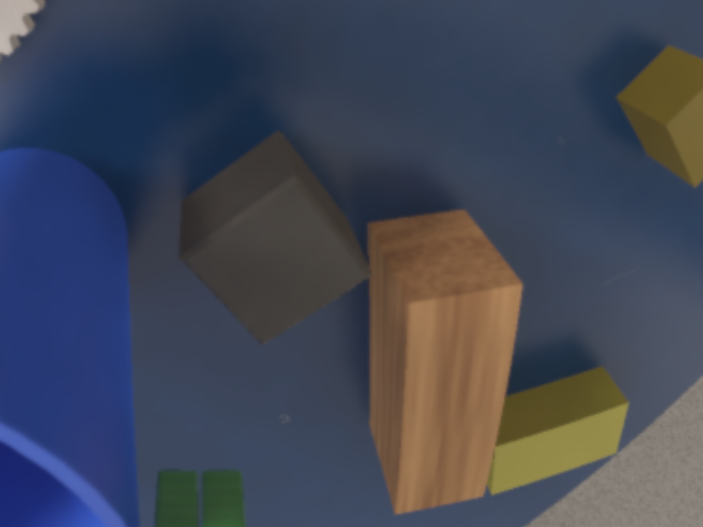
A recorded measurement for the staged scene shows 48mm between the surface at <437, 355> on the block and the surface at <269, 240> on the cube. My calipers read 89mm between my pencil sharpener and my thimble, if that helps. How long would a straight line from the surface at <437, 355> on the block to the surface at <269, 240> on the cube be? 48mm.
